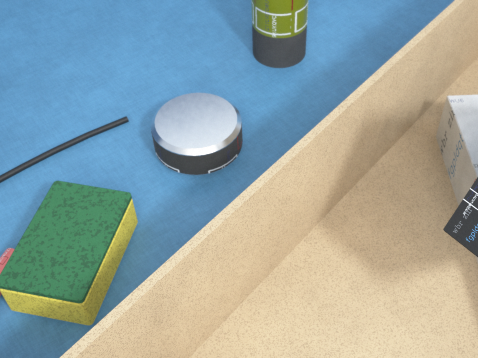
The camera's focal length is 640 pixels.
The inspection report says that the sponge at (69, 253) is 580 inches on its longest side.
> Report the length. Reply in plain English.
I think there's been a mix-up: it looks like 4.4 inches, not 580 inches.
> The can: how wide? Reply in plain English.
My estimate is 3.2 inches.
